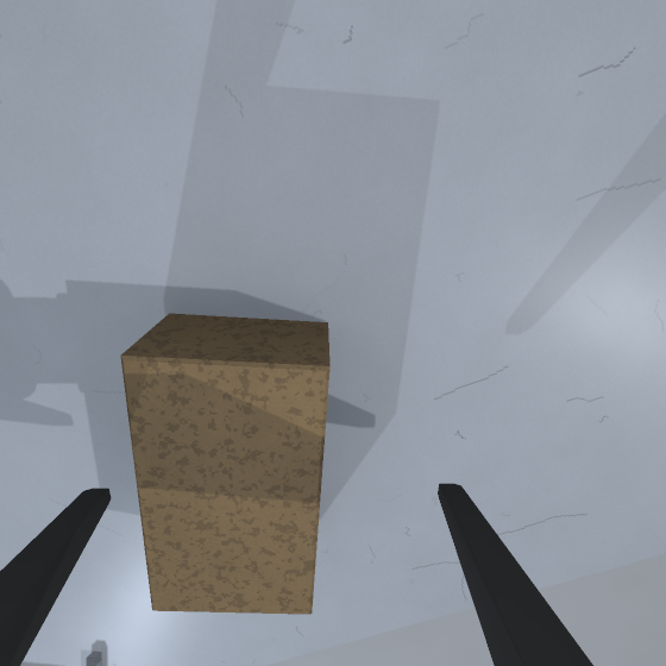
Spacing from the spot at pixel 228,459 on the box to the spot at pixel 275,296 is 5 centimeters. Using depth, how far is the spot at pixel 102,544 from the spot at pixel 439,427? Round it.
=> 14 centimeters
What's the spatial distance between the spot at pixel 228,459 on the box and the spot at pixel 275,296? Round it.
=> 5 centimeters
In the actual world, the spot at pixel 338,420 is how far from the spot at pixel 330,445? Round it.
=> 1 centimeter
